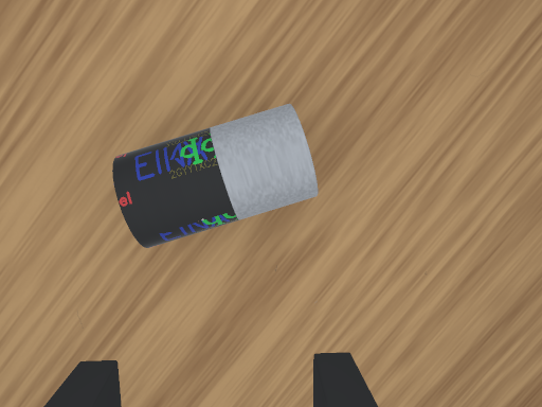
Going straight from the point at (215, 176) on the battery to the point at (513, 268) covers 13.4 cm.
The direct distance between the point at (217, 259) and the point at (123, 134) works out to 5.9 cm.
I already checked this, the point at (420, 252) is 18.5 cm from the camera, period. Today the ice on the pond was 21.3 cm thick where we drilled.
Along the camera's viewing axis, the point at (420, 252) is 18.5 cm out.
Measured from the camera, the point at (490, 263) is 18.8 cm away.
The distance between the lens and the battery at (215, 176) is 13.8 cm.
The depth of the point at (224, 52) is 16.4 cm.
